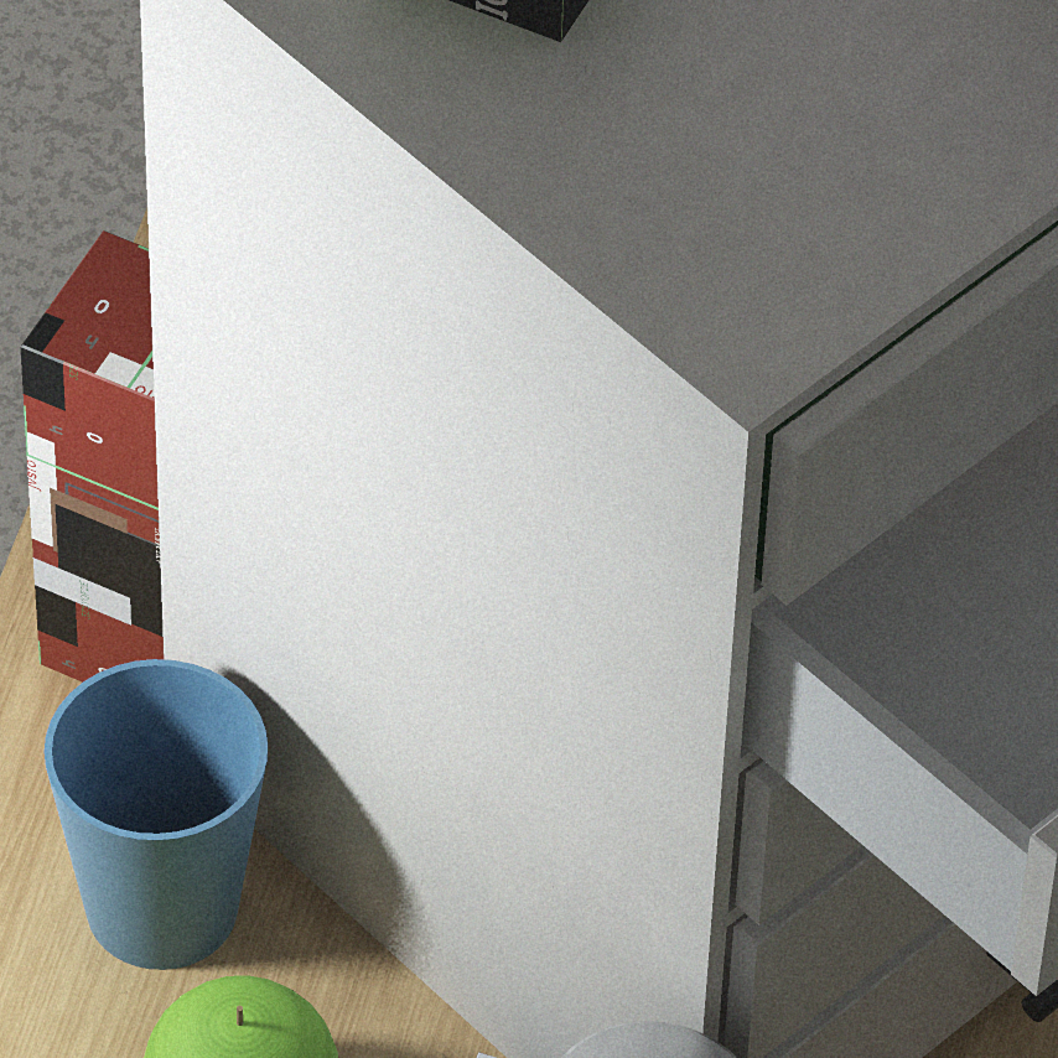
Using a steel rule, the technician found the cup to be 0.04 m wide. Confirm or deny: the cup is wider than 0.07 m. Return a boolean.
False
